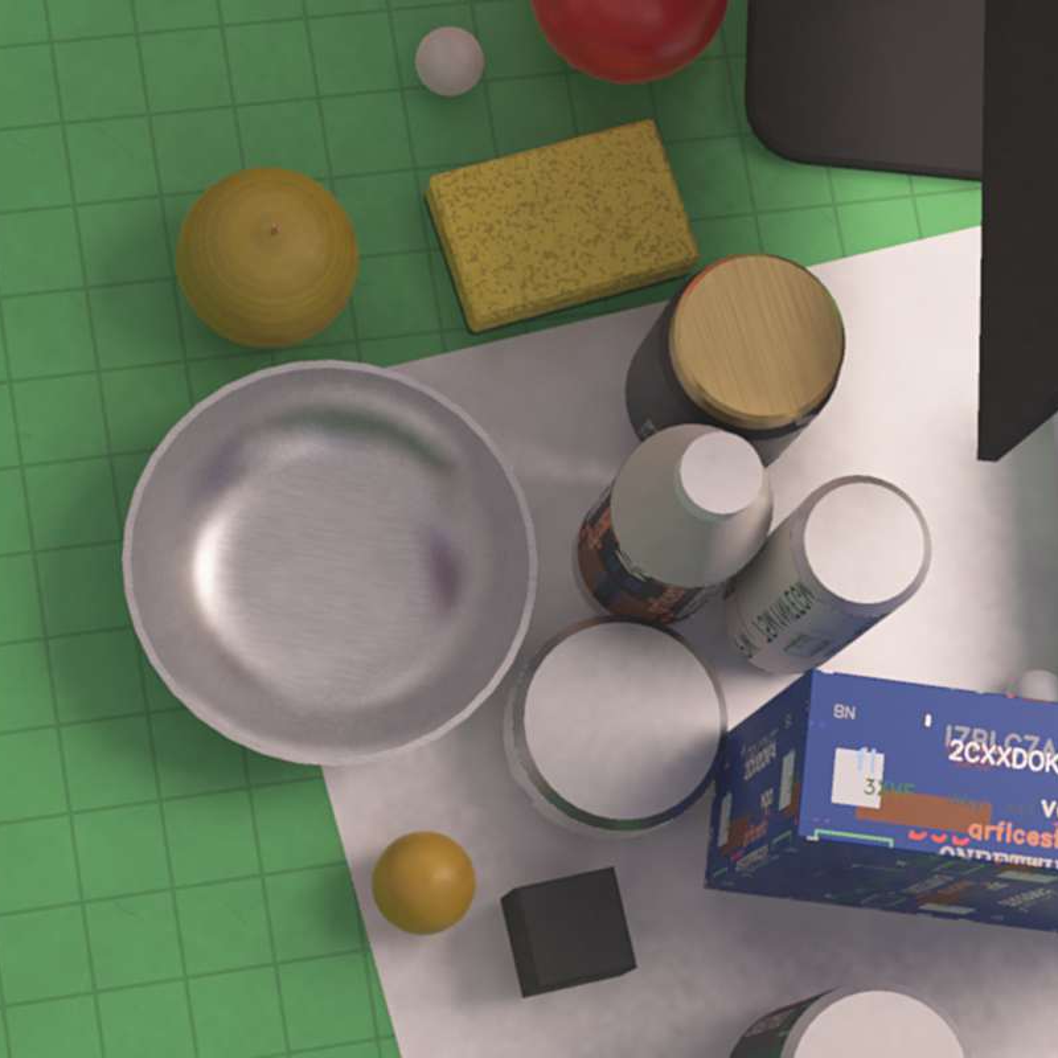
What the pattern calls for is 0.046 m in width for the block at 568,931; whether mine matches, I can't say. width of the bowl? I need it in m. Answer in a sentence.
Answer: The bowl measures 0.158 m across.
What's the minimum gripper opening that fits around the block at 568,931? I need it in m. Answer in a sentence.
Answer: Measured across, the block at 568,931 comes to 0.044 m.
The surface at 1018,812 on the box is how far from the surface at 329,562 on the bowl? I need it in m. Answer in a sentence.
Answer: From the surface at 329,562 on the bowl to the surface at 1018,812 on the box it is 0.303 m.
